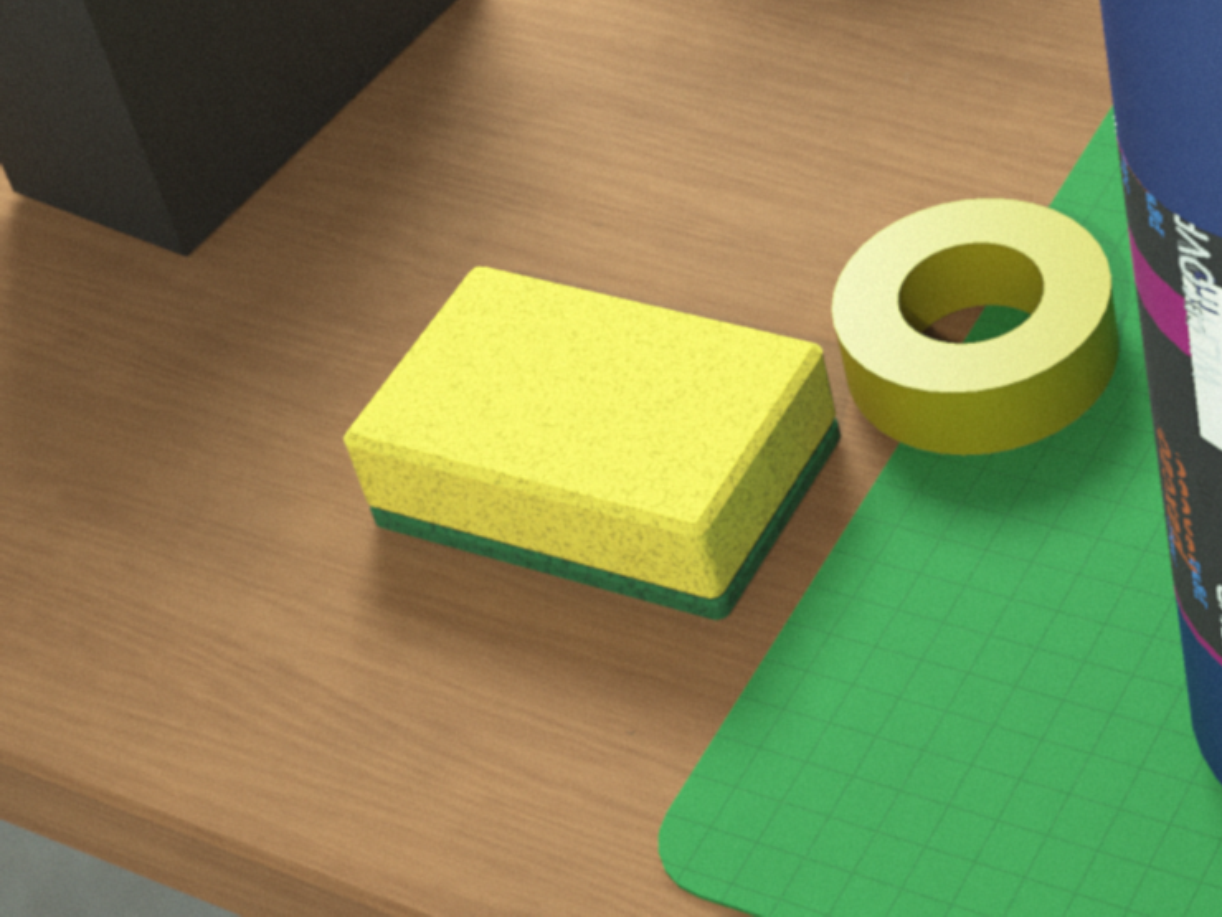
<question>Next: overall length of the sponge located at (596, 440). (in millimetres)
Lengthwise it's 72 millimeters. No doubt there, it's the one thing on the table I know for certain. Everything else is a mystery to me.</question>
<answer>72</answer>
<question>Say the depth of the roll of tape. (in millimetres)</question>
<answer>520</answer>
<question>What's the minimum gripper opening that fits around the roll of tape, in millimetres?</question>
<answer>46</answer>
